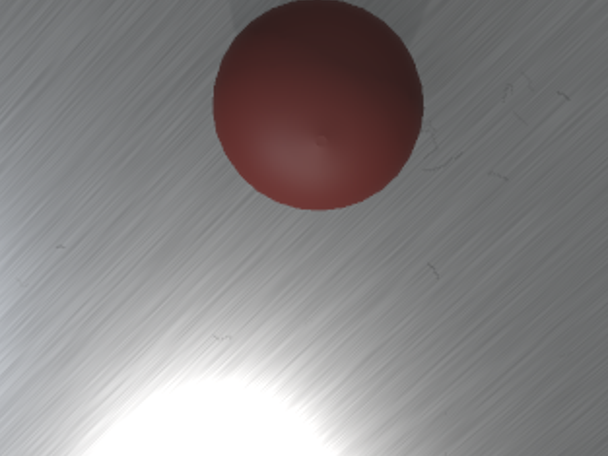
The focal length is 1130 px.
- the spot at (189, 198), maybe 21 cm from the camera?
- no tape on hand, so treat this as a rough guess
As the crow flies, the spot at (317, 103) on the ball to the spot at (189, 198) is 6 cm.
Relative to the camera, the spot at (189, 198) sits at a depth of 24 cm.
